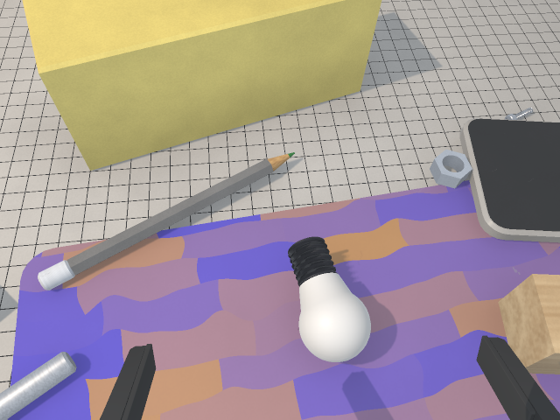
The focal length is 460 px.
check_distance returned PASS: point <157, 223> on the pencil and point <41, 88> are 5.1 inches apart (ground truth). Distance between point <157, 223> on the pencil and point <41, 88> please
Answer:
It's 5.1 inches, as stated.
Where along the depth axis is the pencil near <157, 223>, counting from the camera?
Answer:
The depth is 8.4 inches.
